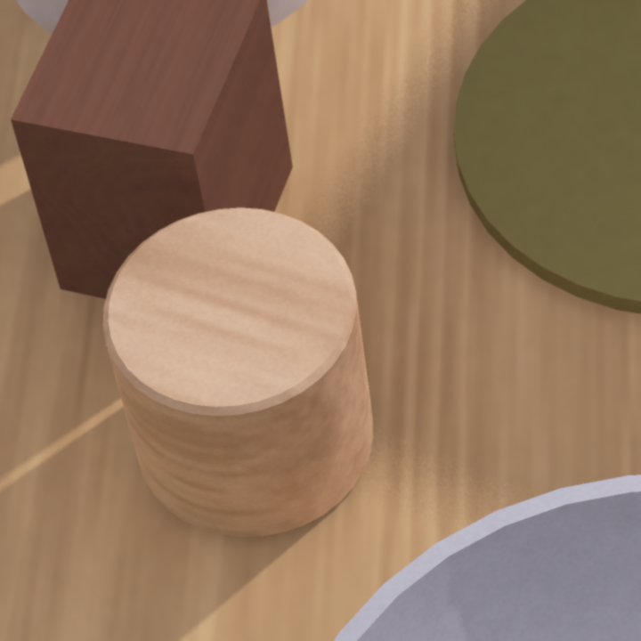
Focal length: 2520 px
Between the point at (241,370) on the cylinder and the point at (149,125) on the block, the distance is 4.9 centimetres.
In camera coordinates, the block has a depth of 43.4 centimetres.
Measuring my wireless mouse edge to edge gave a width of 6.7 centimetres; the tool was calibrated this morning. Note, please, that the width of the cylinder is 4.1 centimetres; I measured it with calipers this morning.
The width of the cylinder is 4.1 centimetres.
